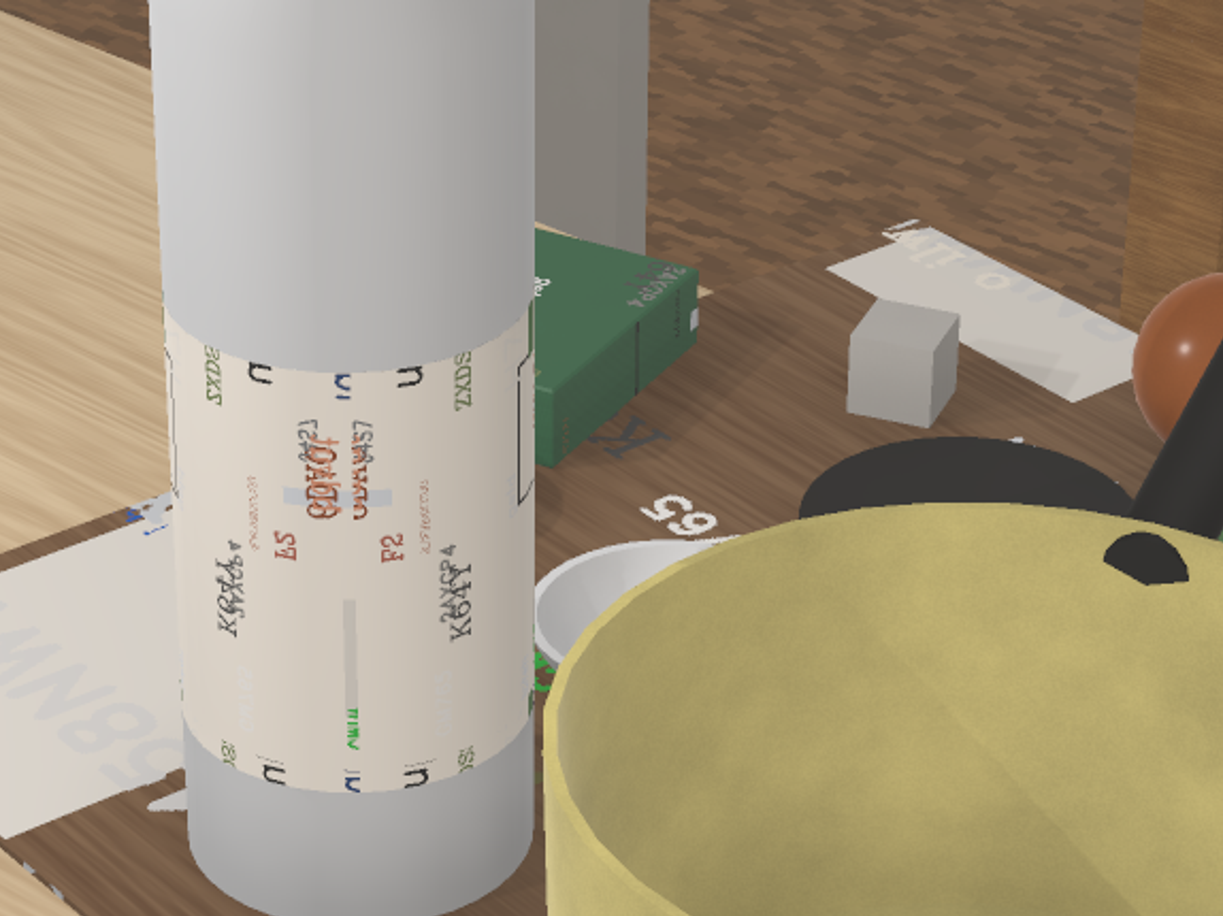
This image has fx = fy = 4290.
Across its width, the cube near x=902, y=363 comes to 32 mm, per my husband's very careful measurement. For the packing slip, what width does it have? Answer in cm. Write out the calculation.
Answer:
True span ≈ 3.2 cm, as given
Answer: 3.2 cm
